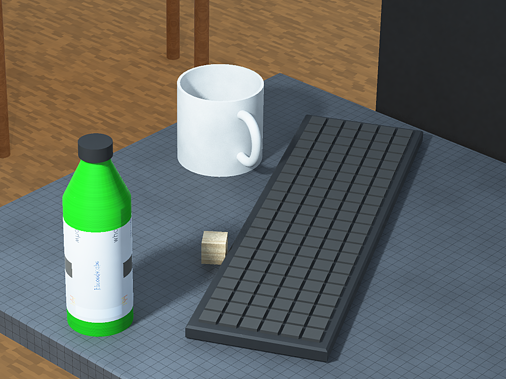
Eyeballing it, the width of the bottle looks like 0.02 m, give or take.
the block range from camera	1.73 m
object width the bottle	0.06 m
